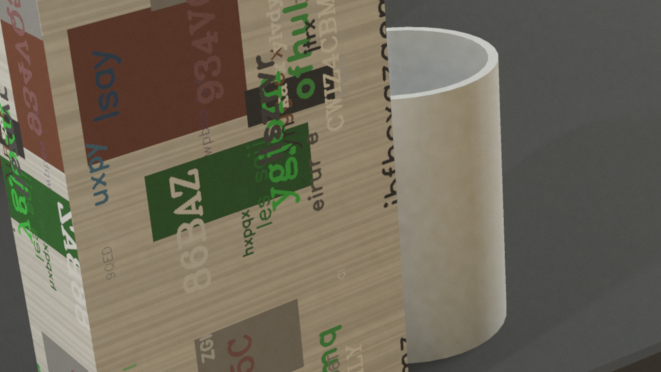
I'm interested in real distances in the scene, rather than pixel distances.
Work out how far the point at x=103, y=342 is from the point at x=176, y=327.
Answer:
2.1cm.
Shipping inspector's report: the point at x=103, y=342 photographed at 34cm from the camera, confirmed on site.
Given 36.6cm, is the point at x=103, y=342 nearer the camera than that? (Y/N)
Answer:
Y.
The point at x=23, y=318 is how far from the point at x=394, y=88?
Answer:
13.6cm.
